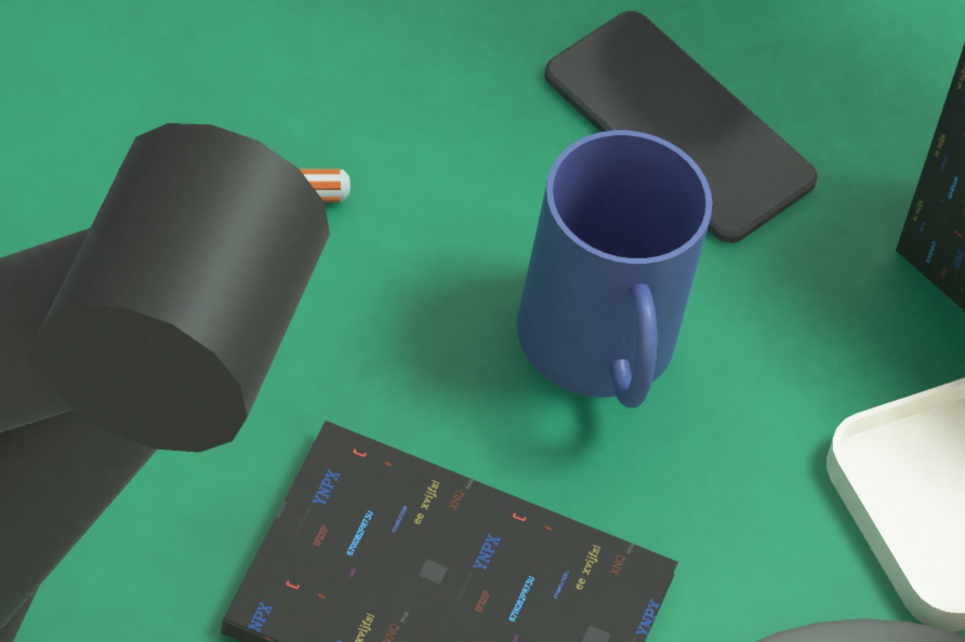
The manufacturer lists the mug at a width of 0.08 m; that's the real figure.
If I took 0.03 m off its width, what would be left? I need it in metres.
0.05 m.
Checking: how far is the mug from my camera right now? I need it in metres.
About 2.17 m.
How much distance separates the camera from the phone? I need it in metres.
About 2.34 m.
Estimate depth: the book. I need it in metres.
About 2.15 m.
